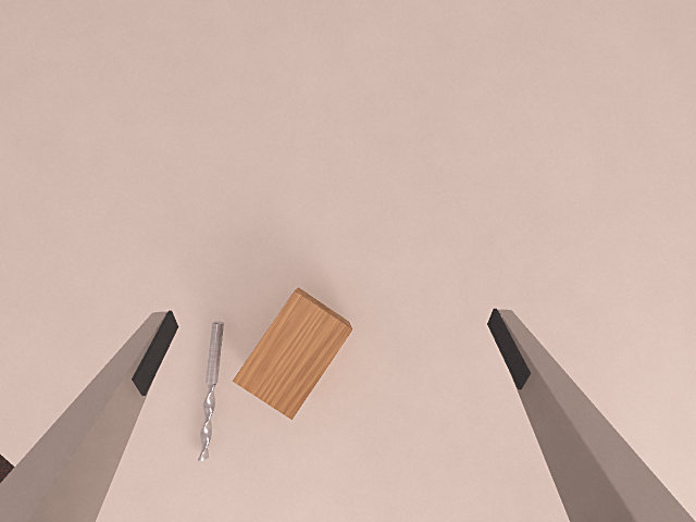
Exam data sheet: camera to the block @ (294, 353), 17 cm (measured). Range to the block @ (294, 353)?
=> 17 cm
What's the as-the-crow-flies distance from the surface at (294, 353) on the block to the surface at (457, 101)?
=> about 17.4 cm
